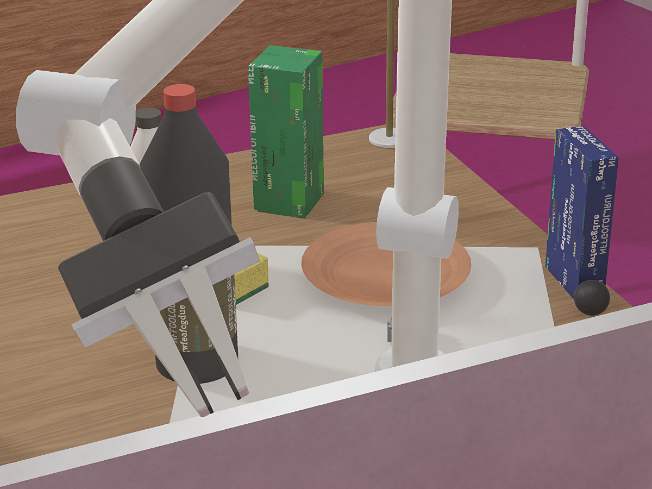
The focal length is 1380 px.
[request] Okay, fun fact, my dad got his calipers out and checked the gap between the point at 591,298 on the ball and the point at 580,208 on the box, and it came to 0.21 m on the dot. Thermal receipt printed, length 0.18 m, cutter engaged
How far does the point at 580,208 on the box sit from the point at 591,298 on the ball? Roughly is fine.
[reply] 0.21 m
